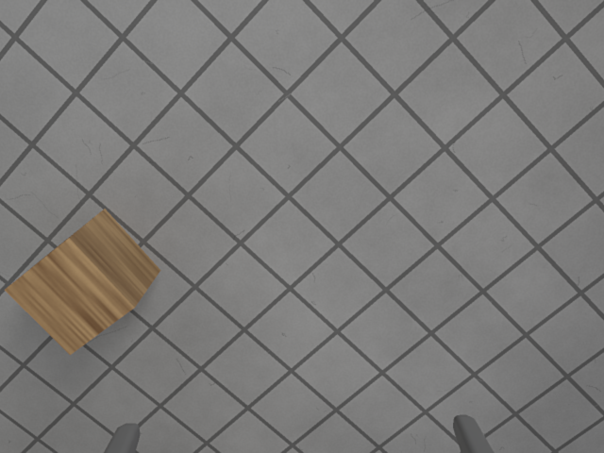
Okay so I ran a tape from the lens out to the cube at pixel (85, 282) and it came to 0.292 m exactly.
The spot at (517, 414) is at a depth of 0.357 m.
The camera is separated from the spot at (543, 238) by 0.319 m.
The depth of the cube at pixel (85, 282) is 0.292 m.
